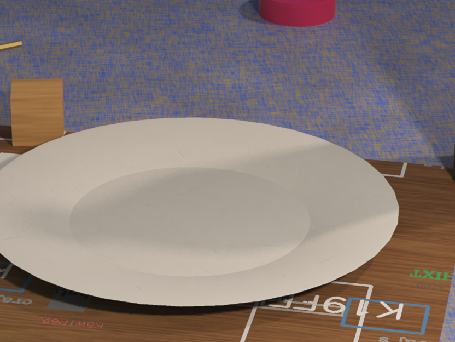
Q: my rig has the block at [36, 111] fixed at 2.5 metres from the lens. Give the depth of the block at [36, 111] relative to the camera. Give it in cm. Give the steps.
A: Depth = 250.0 cm, as given
So the depth is 250.0 cm.
